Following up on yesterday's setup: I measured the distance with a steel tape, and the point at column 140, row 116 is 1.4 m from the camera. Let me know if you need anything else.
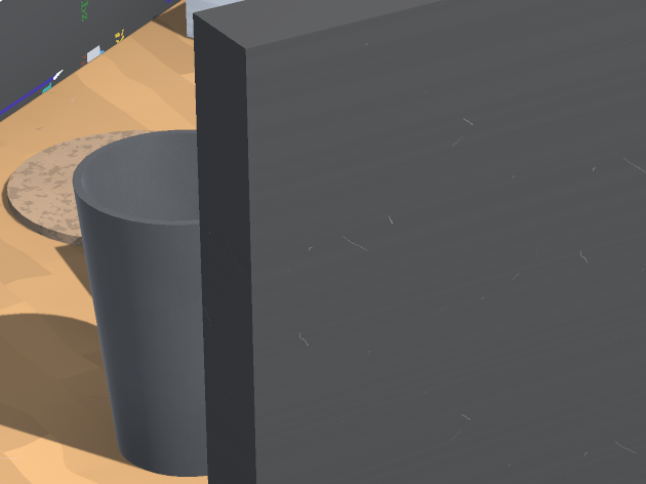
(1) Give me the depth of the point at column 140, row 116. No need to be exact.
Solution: The depth of the point at column 140, row 116 is 1.4 m.
